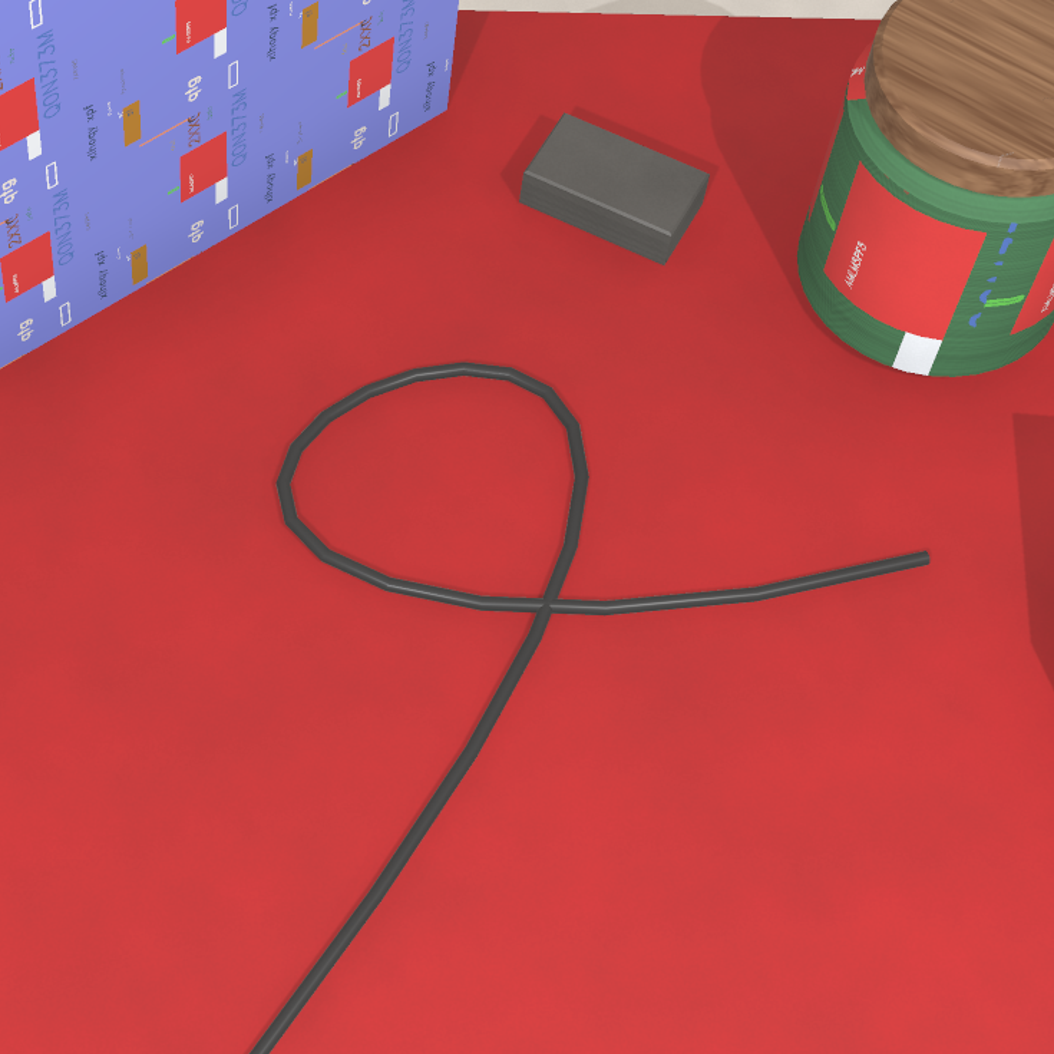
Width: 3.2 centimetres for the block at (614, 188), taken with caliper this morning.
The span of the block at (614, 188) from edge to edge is 3.2 centimetres.
